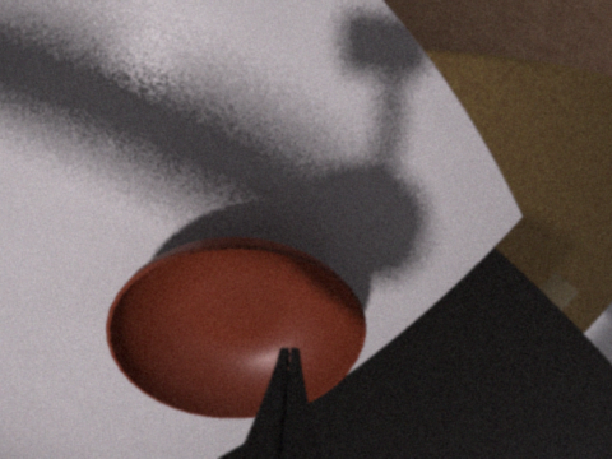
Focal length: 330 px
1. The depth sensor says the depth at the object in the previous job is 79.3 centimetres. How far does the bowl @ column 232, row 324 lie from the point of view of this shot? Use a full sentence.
In camera coordinates, the bowl @ column 232, row 324 has a depth of 27.2 centimetres.
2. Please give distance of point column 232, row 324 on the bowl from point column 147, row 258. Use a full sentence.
The straight-line distance between point column 232, row 324 on the bowl and point column 147, row 258 is 9.4 centimetres.
